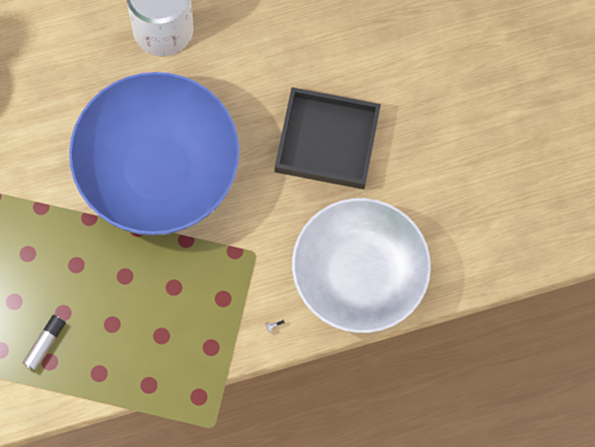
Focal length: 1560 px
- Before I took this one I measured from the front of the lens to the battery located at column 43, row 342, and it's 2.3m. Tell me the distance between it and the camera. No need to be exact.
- 2.3m
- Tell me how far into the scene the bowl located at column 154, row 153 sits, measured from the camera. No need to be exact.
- About 2.4m
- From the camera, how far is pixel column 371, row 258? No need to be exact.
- About 2.4m
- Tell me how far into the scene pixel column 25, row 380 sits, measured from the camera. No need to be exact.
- About 2.3m
